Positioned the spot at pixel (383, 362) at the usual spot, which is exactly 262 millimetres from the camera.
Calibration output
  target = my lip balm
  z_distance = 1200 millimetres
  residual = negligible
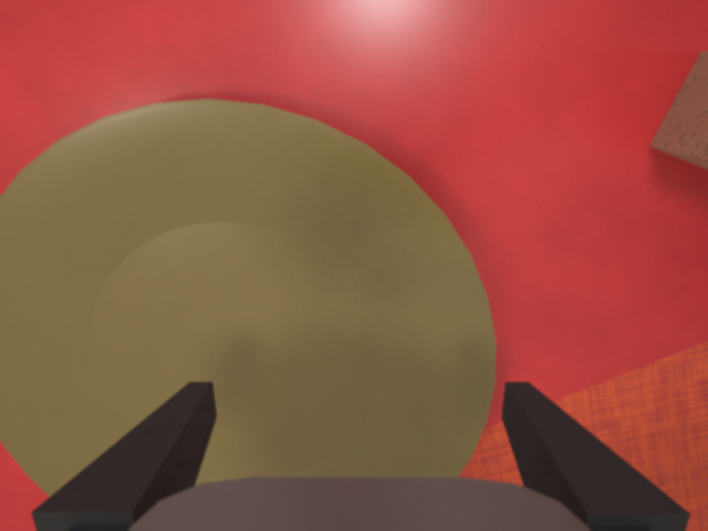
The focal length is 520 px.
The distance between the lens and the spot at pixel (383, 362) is 262 millimetres.
